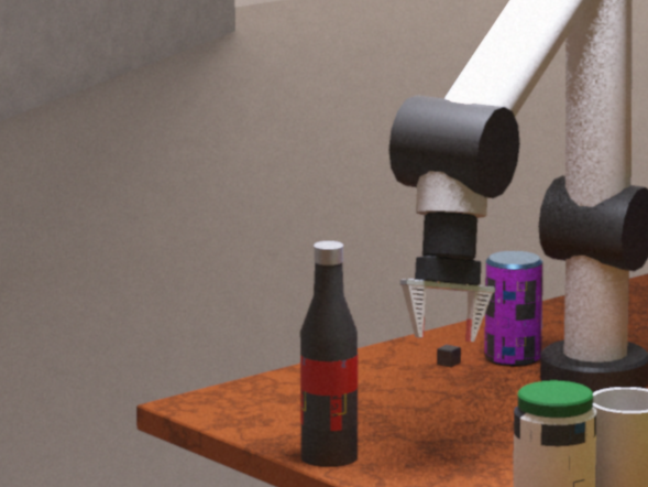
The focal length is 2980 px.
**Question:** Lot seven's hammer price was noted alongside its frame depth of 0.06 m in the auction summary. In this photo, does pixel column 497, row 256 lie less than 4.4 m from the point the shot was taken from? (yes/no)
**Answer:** yes

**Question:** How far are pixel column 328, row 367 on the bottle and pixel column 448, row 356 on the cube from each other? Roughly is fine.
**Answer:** About 0.4 m, straight-line.

